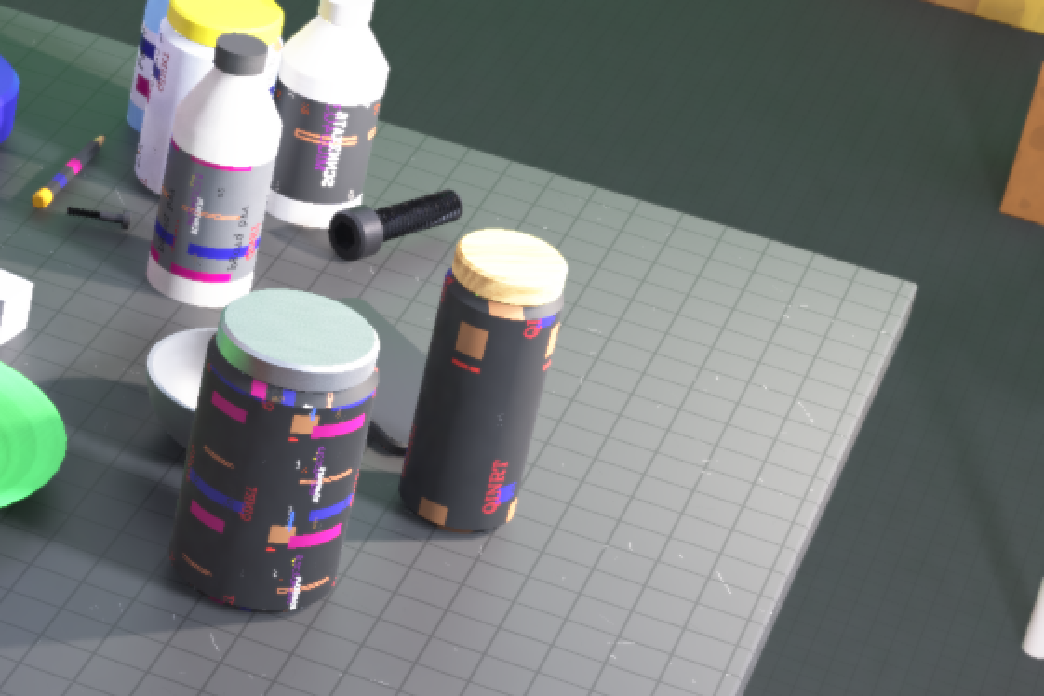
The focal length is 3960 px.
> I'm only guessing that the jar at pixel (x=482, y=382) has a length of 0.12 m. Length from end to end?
About 0.16 m.
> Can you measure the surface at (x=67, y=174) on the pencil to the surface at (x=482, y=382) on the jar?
About 0.4 m.
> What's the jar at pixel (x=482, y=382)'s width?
About 0.06 m.
